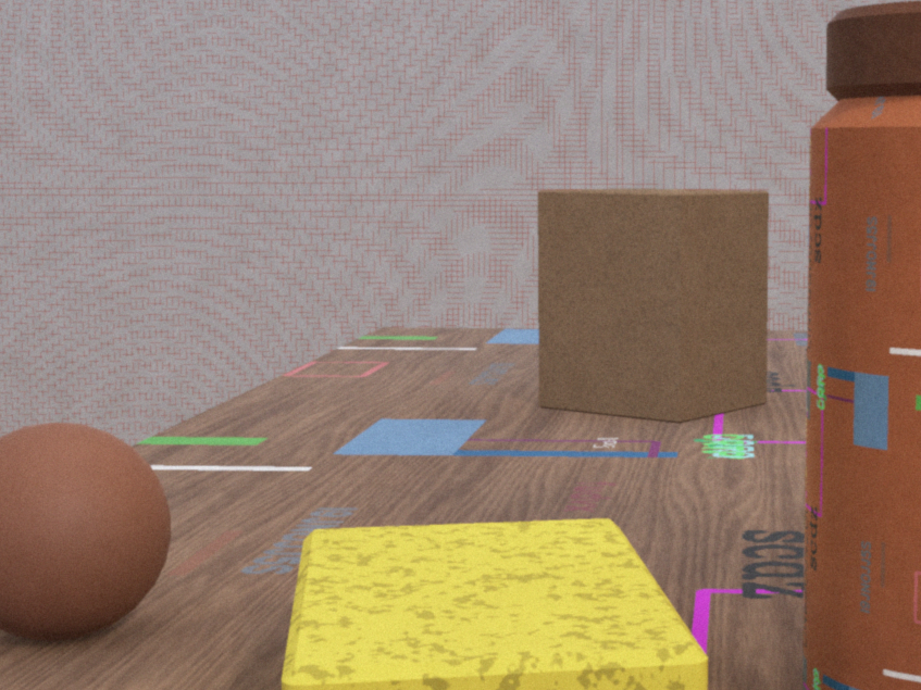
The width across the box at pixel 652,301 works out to 9.3 cm.
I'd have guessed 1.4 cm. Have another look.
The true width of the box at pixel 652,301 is 9.3 cm.
